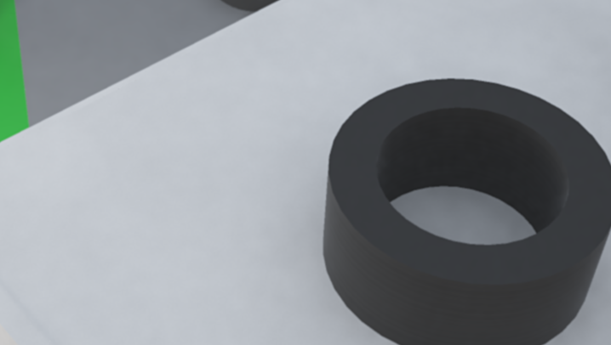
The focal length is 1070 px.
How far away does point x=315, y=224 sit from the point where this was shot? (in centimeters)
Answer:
about 46 cm
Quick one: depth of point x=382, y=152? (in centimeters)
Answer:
about 44 cm
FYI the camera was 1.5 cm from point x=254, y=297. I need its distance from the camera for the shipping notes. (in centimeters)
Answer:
1.5 cm can't be right. It looks like about 43 cm.
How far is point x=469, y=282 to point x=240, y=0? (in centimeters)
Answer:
about 95 cm
